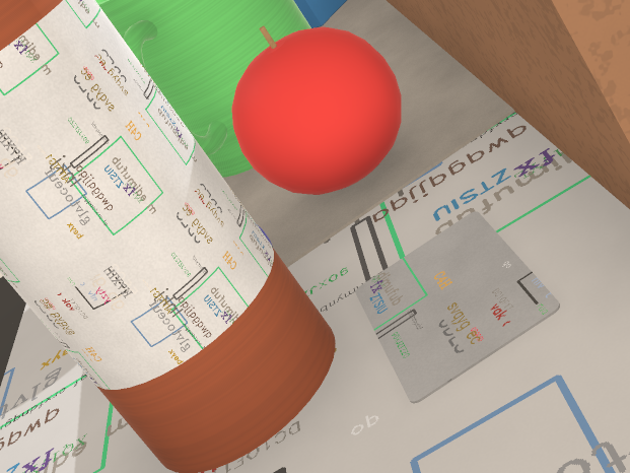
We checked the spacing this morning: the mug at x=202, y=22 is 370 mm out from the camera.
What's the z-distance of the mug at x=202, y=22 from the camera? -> 370 mm
